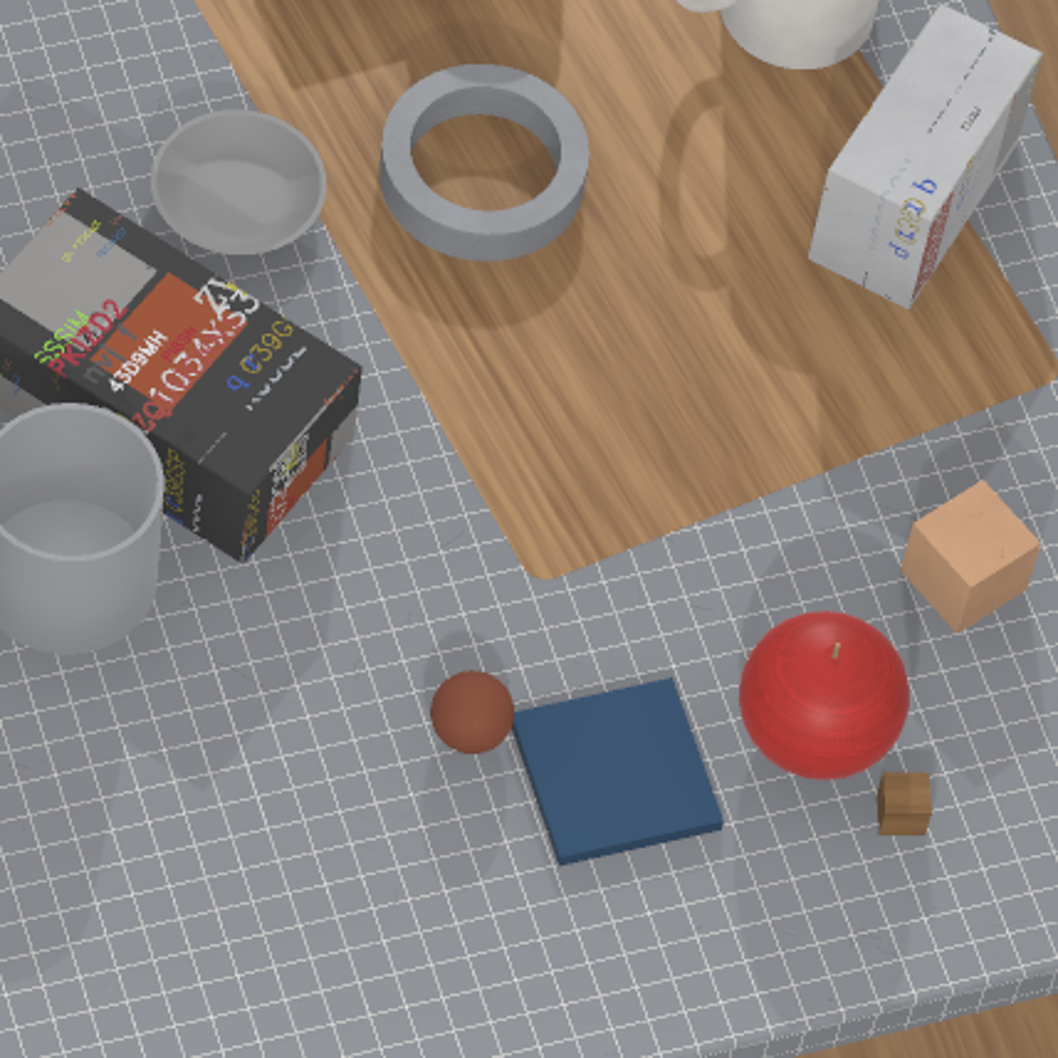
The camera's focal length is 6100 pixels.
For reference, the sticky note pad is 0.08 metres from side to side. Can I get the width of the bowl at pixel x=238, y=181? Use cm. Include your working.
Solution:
Distance ≈ 305.9 cm
Opposite edges: (152, 181), (325, 181)
Size in the image = 325 - 152 = 173 px
True size = distance * size in the image / focal length = 305.9 * 173 / 6100 = 8.7 cm
